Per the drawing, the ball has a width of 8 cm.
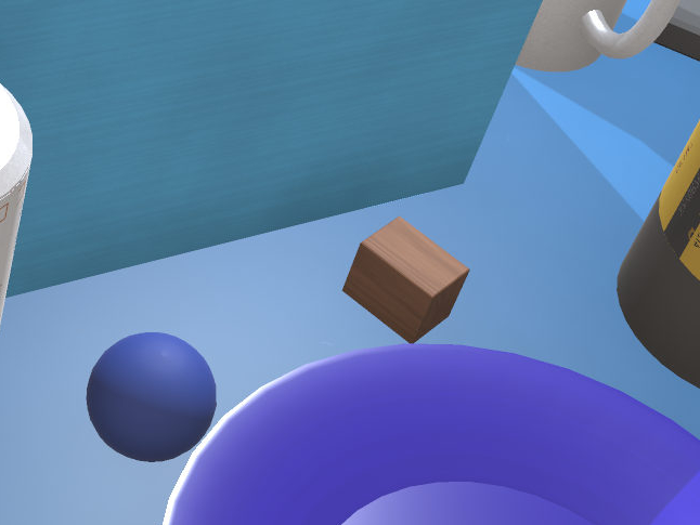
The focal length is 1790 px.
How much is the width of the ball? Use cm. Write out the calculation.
True span ≈ 8.0 cm (as stated)
There's nothing to calculate: the width is 8.0 cm.
